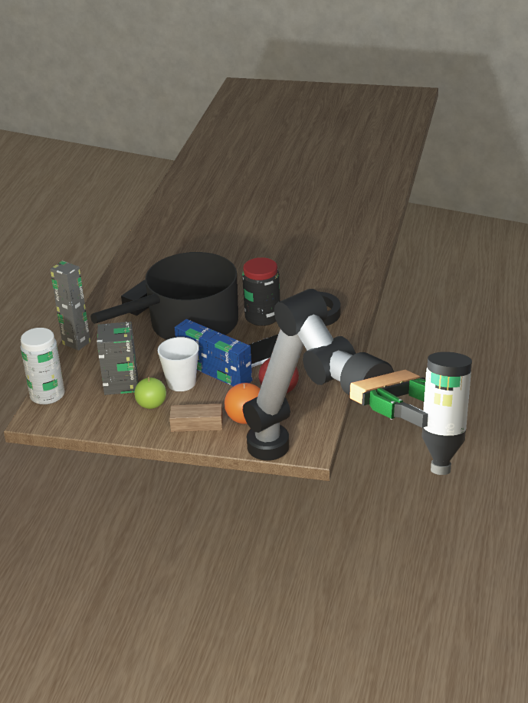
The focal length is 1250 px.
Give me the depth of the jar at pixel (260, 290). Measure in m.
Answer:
Roughly 2.69 m
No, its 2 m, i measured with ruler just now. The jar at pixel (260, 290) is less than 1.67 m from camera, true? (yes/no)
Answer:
No
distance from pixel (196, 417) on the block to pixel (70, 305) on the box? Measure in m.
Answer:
Roughly 0.3 m
